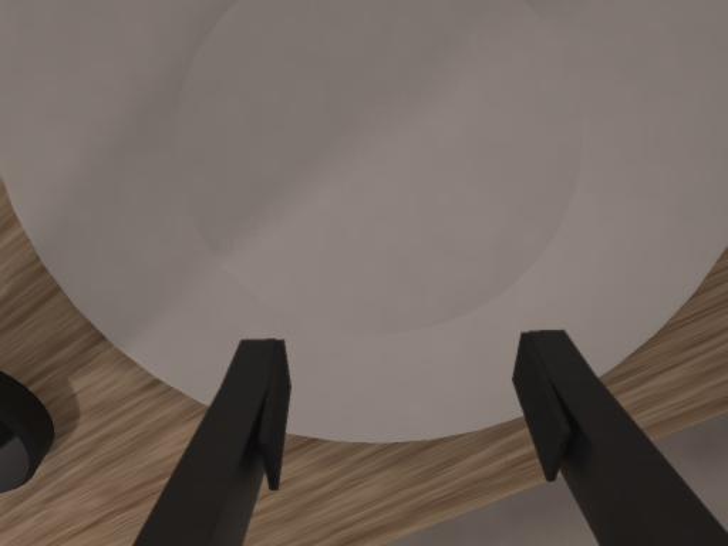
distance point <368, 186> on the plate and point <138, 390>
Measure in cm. The distance is about 16.5 centimetres.
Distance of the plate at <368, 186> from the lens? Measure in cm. That's 20.4 centimetres.
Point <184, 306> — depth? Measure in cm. Maybe 22.7 centimetres.
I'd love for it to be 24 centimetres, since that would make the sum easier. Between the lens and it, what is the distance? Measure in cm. About 22.7 centimetres.
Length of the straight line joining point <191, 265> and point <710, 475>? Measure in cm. ~56.4 centimetres
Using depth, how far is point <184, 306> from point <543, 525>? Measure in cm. Around 53.9 centimetres.
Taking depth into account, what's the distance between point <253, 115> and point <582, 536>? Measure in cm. Close to 57.4 centimetres.
